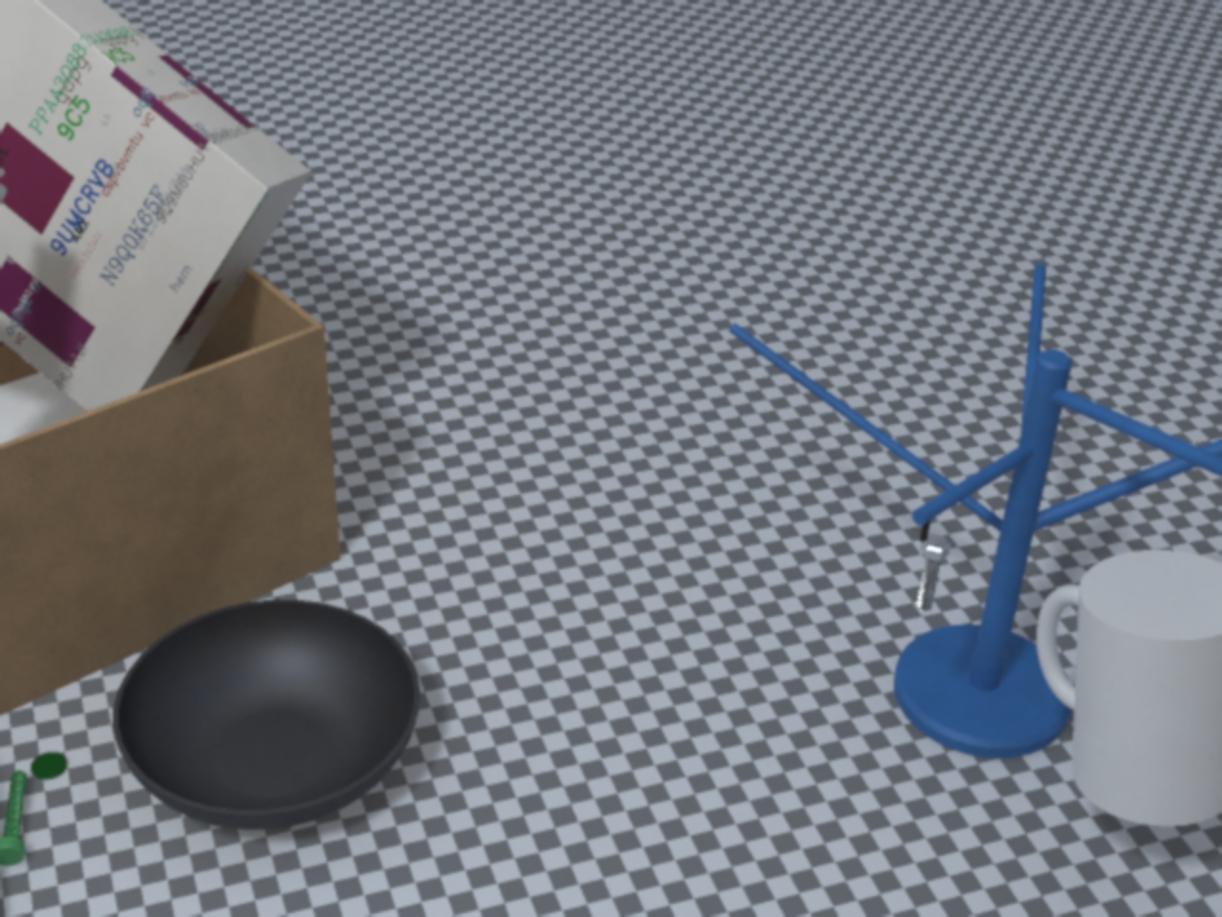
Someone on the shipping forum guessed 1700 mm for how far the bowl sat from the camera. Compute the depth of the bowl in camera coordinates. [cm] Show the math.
True size ≈ 15.8 cm
Endpoints: (113, 714), (417, 714)
Size in the image = 417 - 113 = 304 px
Focal length ≈ 1820 px
Distance = focal length * true size / size in the image = 1820 * 15.8 / 304 = 94.6 cm
